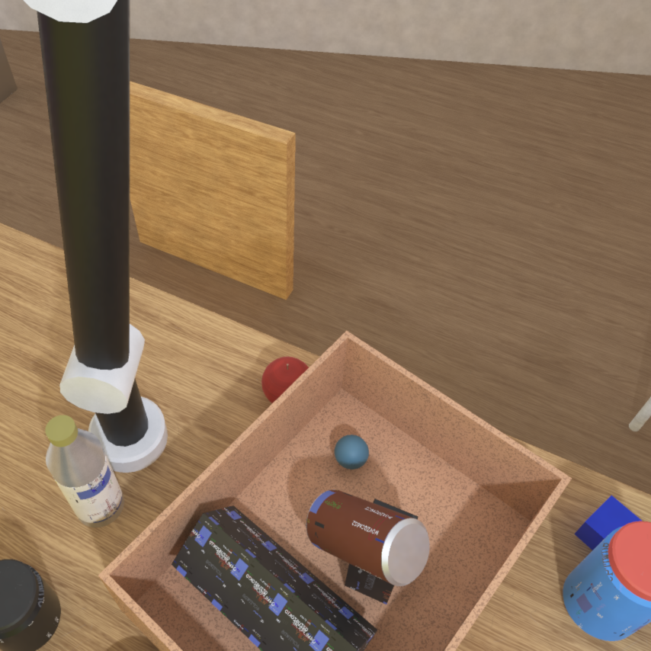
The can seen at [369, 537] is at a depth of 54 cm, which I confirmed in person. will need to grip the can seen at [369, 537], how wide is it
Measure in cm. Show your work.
Depth = 54.0 cm (given)
Edge pixels: (354, 564), (382, 506)
Size in the image = √((382 − 354)² + (564 − 506)²) = 64 px
Focal length ≈ 700 px
Real size = depth × size in the image ÷ focal length = 54.0 × 64 ÷ 700 = 4.9 cm
